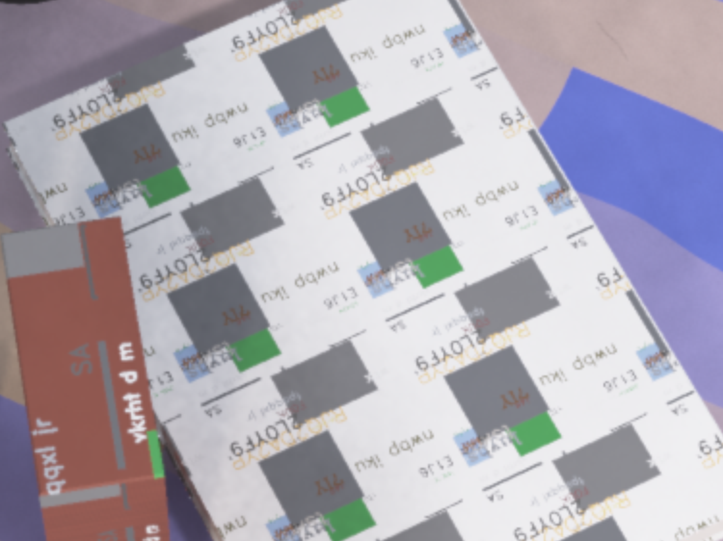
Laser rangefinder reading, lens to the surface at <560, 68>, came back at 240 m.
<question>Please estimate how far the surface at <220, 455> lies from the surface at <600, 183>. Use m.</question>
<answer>0.2 m.</answer>
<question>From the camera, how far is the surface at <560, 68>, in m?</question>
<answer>I think there's been a mix-up: it looks like 1.3 m, not 240 m.</answer>
